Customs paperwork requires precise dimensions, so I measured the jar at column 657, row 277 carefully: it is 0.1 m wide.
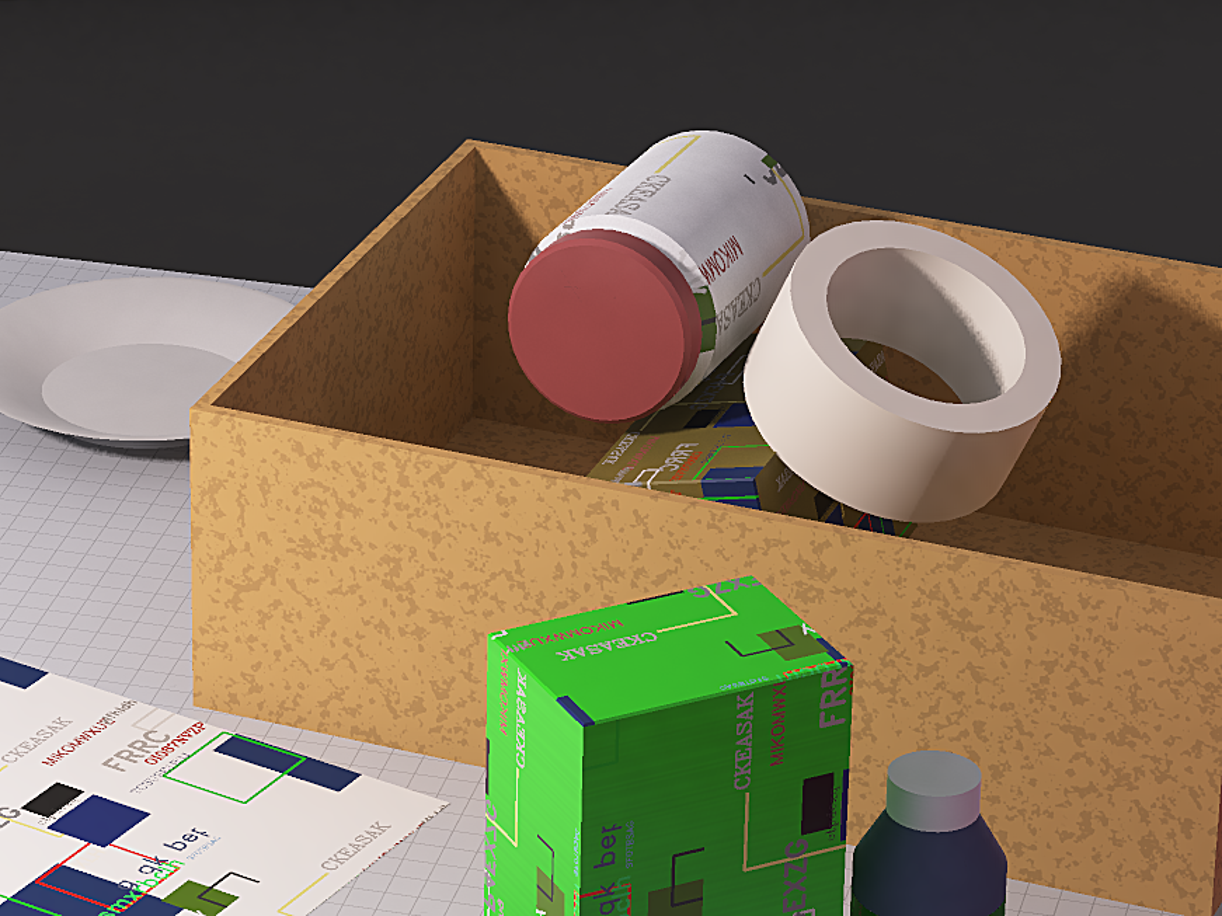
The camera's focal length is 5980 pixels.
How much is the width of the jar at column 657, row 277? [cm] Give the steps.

Real span ≈ 10.0 cm (from the question)
No estimate is needed, so the answer is 10.0 cm.
